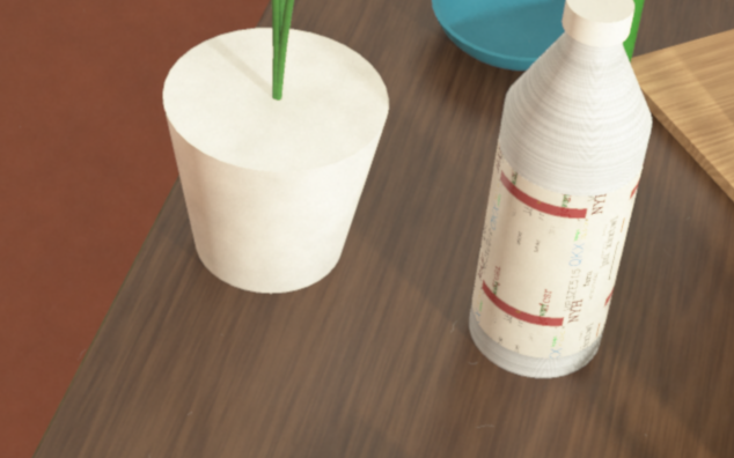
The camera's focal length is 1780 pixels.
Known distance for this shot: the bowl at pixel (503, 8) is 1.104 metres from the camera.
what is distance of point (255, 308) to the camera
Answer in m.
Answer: 0.911 metres
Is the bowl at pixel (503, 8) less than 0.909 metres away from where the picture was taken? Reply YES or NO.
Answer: NO
